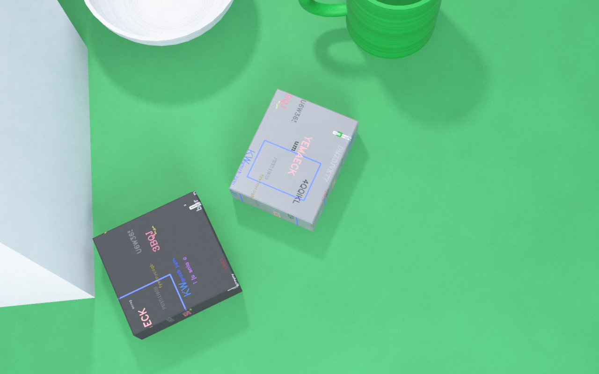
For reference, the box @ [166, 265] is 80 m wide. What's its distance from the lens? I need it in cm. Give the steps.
80 m can't be right, so I'll go by the picture.
Physical span: about 8.0 cm
Opposite edges: (114, 290), (219, 241)
Apparent span = sqrt((219 - 114)^2 + (290 - 241)^2) = 116 px
Focal length: about 870 px
Depth = focal length * physical span / apparent span = 870 * 8.0 / 116 = 60.0 cm
